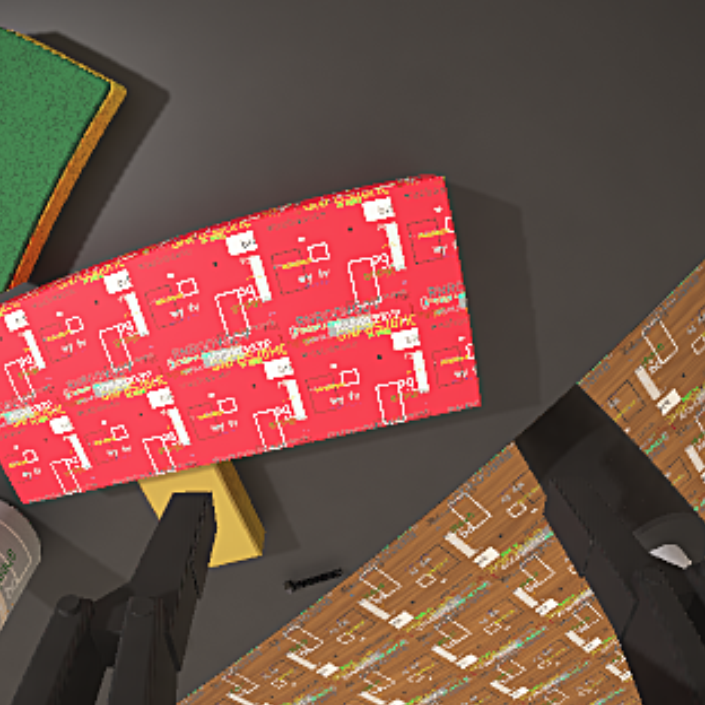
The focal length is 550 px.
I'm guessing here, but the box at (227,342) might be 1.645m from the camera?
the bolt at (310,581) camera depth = 0.315m
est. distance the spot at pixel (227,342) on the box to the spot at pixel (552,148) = 0.177m
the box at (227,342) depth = 0.222m
